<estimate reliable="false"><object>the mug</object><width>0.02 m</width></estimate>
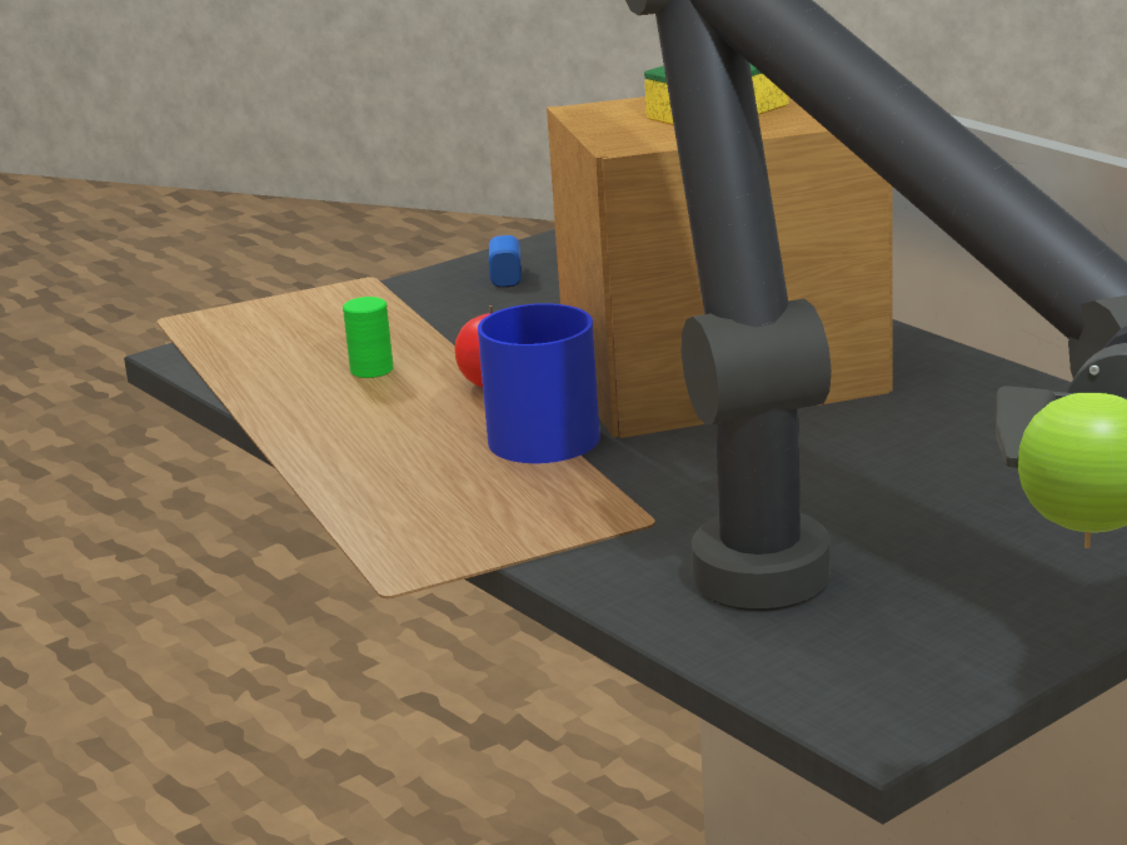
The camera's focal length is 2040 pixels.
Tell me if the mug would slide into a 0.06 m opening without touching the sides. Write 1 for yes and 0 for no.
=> 0
